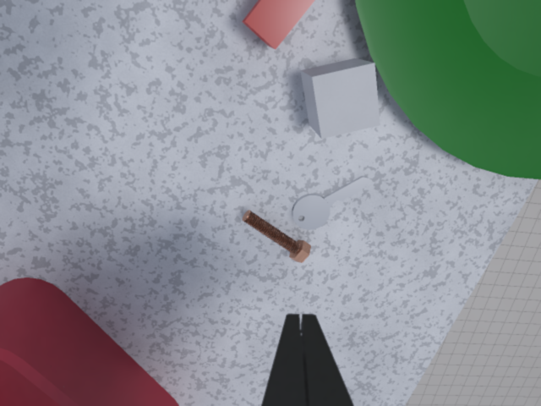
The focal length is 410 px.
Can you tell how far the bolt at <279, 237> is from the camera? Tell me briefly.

Somewhere near 246 millimetres.

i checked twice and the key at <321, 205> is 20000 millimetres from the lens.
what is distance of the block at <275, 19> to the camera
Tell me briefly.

It's roughly 183 millimetres from the lens.

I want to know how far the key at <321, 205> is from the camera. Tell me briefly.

20000 millimetres can't be right. It looks like about 248 millimetres.

